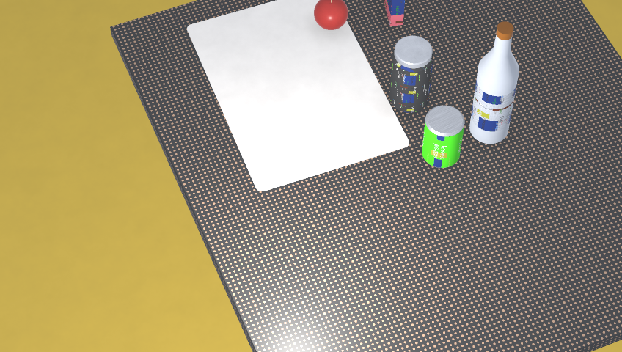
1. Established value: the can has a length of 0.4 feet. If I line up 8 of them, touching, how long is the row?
3.2 feet
